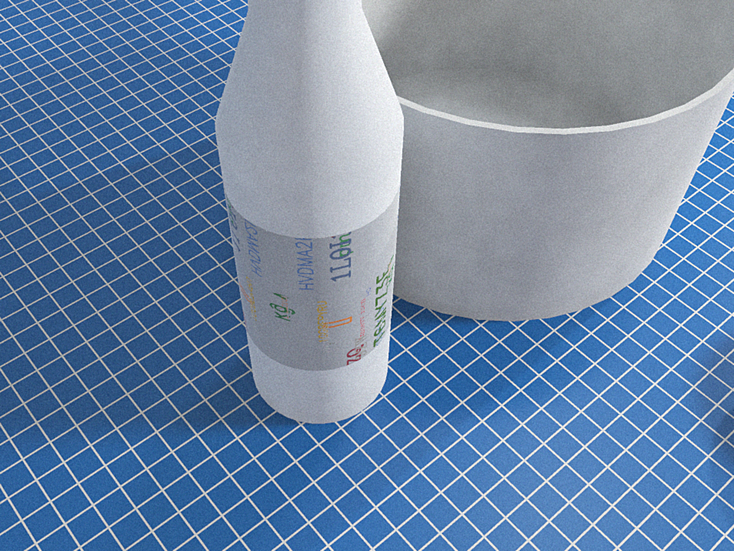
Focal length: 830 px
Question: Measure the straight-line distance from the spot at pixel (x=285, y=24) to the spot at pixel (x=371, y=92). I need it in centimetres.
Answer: 3.3

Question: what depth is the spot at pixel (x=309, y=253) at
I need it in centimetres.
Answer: 26.8

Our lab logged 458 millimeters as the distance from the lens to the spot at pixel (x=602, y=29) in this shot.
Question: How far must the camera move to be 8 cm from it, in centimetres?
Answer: 37.8

